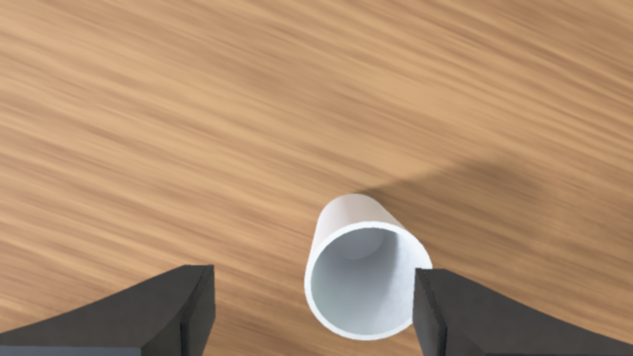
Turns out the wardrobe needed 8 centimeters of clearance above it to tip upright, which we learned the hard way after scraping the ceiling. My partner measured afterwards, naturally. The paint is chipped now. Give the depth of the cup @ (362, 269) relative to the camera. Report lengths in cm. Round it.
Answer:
38
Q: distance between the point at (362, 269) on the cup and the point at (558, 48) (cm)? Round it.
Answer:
19
